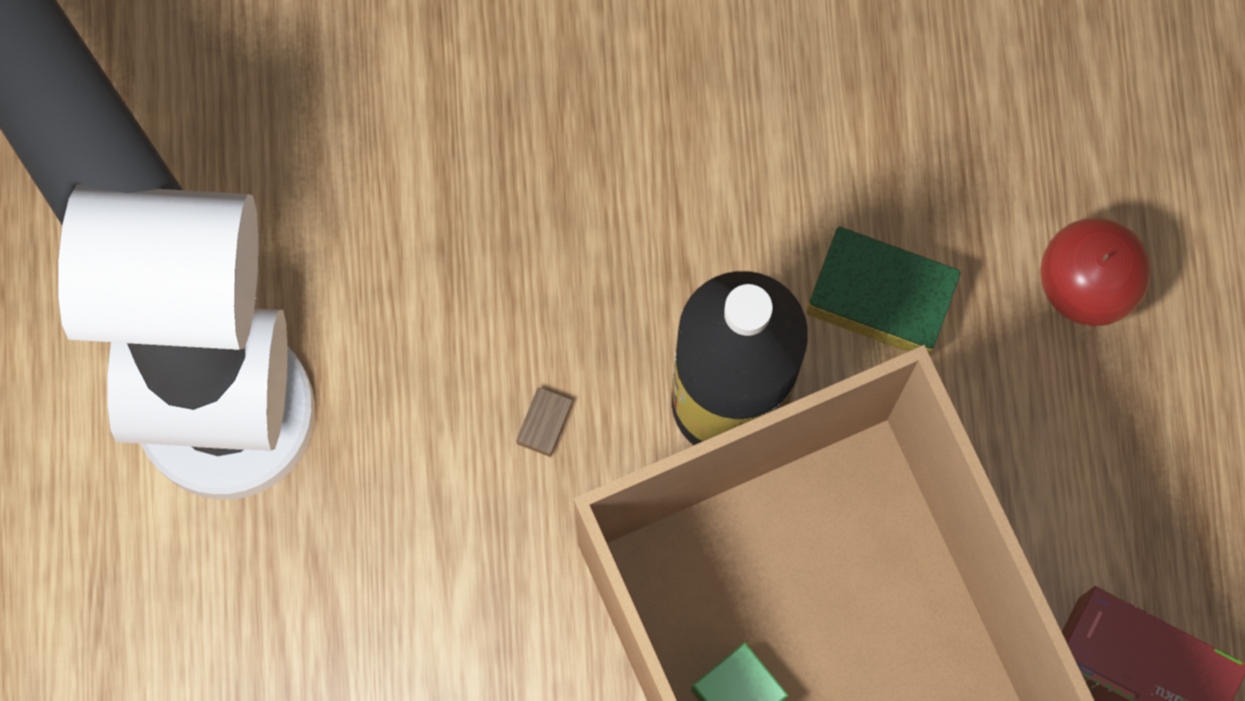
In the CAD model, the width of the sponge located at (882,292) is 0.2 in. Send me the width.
I think there's been a mix-up: it looks like 0.2 feet, not 0.2 in.
